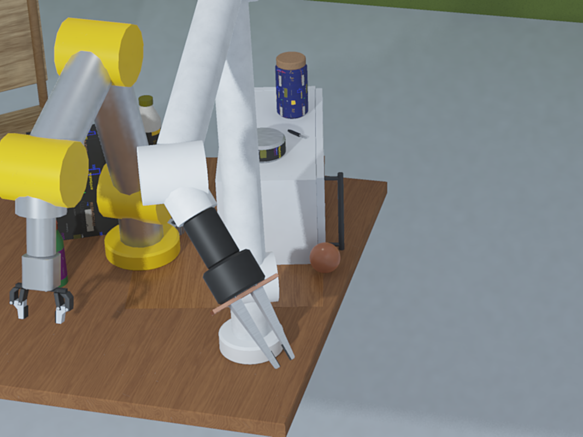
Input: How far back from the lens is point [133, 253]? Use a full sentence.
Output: Point [133, 253] sits 2.84 metres from the camera.
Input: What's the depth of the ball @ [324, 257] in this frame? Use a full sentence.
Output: The camera sees the ball @ [324, 257] at a depth of 2.79 metres.
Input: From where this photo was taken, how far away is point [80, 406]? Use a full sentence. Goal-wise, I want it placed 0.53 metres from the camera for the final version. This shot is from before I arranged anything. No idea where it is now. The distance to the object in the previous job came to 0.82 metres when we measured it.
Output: Relative to the camera, point [80, 406] sits at a depth of 2.53 metres.
